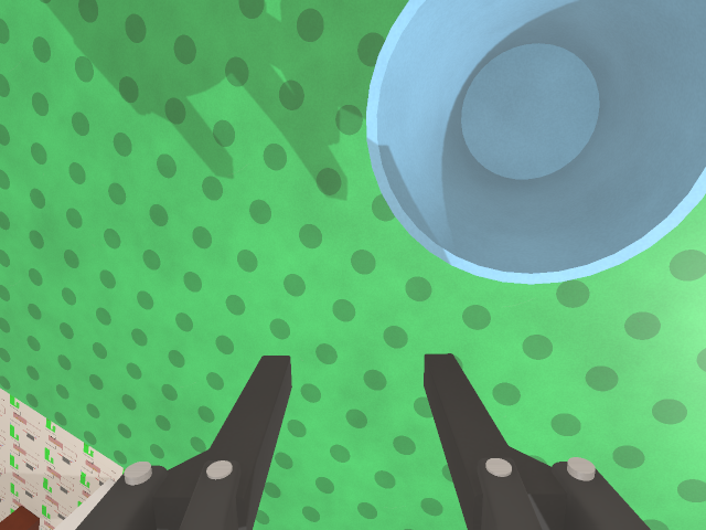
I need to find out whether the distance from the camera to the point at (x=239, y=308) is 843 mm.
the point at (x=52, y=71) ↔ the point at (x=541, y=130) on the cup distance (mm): 268
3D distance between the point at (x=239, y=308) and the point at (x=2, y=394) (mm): 2007
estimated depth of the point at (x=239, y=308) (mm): 268
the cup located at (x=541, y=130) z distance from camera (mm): 180
